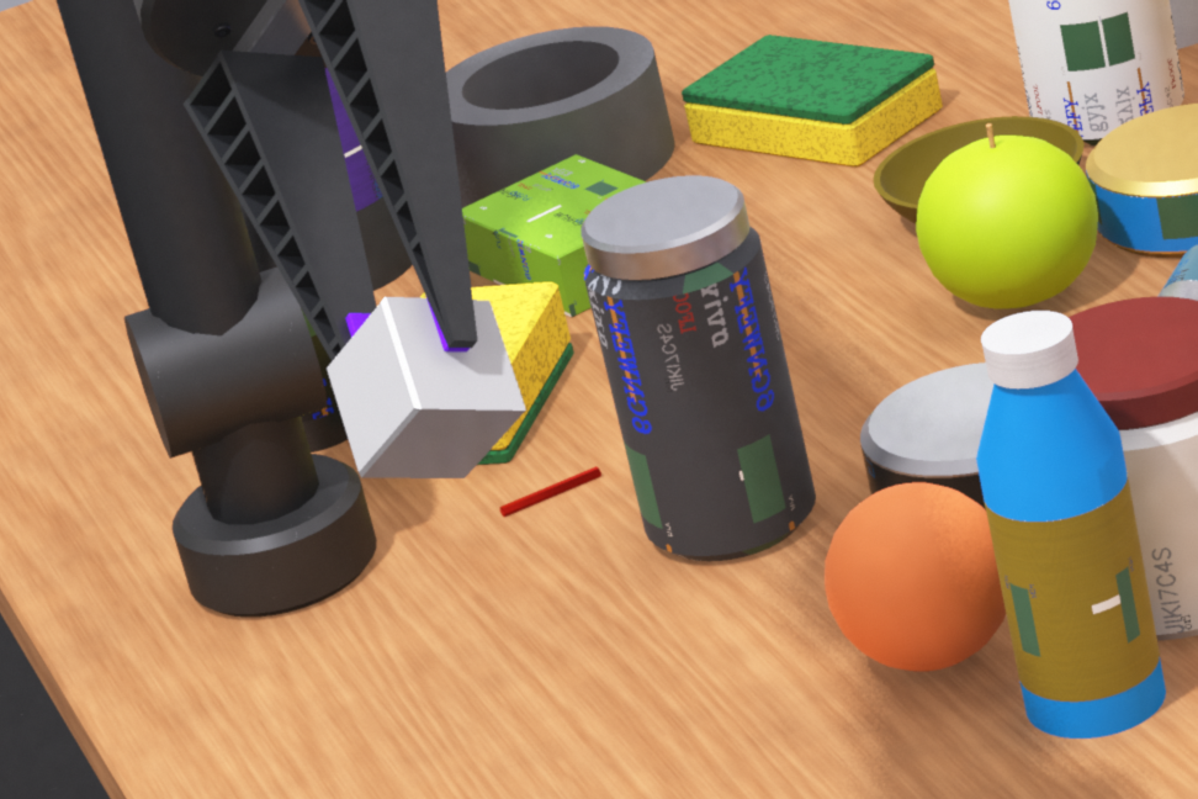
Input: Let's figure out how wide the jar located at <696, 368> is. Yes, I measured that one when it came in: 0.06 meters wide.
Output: 0.06 meters
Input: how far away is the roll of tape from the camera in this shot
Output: 1.68 meters
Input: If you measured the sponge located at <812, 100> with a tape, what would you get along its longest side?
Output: 0.1 meters
